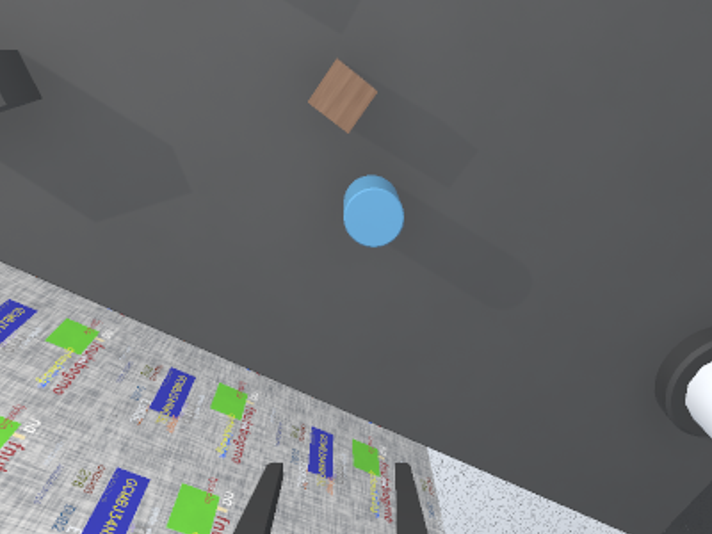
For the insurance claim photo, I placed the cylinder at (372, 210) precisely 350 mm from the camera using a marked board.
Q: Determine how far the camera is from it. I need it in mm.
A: 350 mm
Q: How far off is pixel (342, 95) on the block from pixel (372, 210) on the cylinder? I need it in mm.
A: 65 mm
